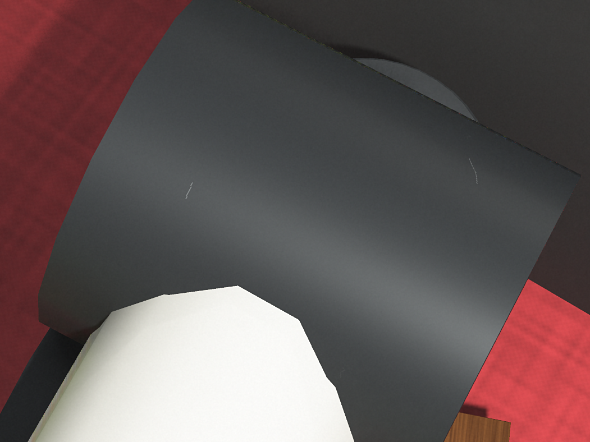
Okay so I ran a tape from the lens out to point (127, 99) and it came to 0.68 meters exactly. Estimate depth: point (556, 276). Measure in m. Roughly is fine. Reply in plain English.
Measured from the camera, point (556, 276) is 1.09 meters away.
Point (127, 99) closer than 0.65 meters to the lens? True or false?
false
